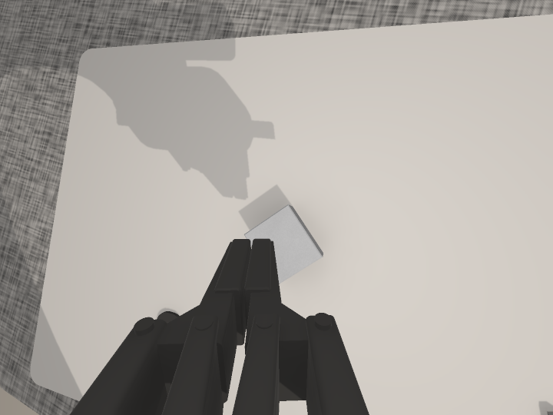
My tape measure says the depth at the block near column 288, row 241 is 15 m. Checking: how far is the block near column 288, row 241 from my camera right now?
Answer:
I think there's been a mix-up: it looks like 15.4 centimeters, not 15 m.
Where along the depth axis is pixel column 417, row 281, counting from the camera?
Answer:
Approx. 15.4 centimeters.
